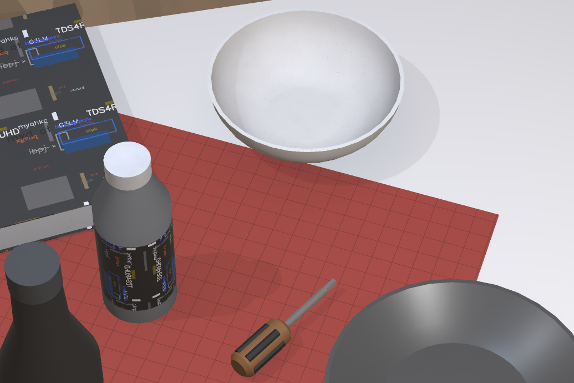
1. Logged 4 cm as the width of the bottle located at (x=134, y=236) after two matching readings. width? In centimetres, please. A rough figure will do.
4 cm
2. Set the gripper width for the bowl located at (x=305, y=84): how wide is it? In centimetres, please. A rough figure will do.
11 cm
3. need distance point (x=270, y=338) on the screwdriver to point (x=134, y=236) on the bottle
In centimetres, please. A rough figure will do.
9 cm
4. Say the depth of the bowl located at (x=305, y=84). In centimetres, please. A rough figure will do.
104 cm
